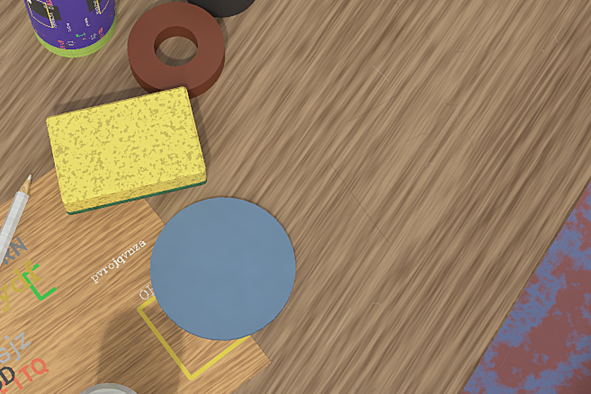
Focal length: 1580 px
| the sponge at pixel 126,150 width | 7 centimetres |
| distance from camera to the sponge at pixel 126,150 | 110 centimetres |
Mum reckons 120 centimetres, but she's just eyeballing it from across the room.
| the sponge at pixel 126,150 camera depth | 110 centimetres |
